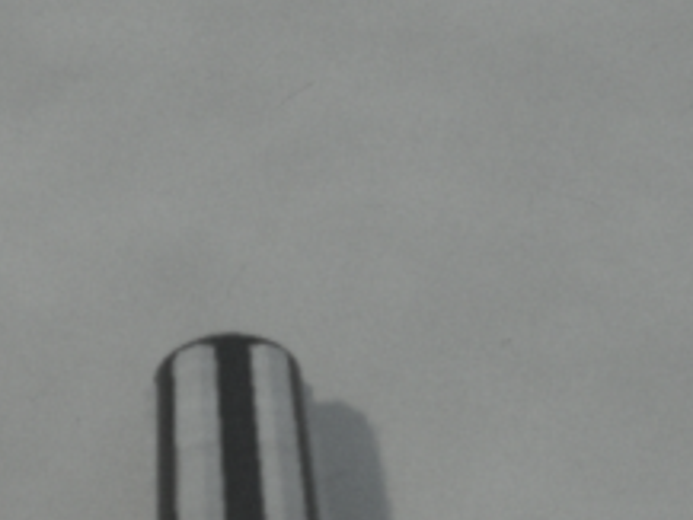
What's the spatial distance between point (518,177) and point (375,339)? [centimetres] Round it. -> Around 5 centimetres, point to point.
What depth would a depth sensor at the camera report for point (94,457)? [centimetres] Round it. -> I'd say 14 centimetres.
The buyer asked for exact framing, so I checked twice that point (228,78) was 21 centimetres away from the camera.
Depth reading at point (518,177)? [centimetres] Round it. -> That's 19 centimetres.
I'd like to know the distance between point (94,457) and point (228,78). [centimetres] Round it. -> I get 9 centimetres.
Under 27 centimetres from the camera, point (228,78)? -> Yes
